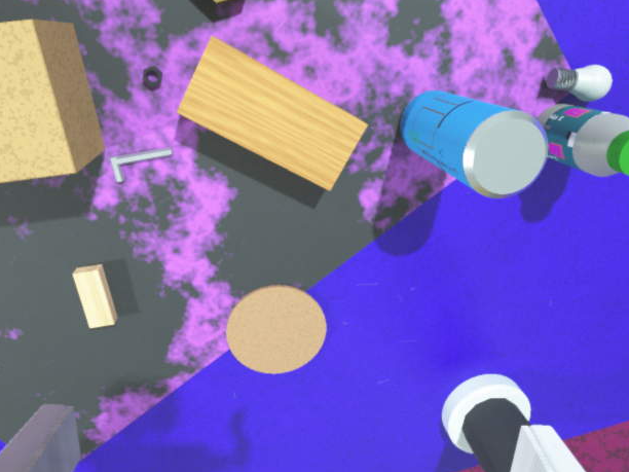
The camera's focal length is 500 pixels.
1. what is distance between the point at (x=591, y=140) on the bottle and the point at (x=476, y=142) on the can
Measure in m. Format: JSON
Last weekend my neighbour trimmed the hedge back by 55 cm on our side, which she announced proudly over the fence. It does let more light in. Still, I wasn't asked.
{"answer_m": 0.132}
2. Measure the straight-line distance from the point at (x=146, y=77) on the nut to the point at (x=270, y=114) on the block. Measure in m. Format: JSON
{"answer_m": 0.099}
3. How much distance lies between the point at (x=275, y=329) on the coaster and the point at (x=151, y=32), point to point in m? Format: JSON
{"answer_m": 0.27}
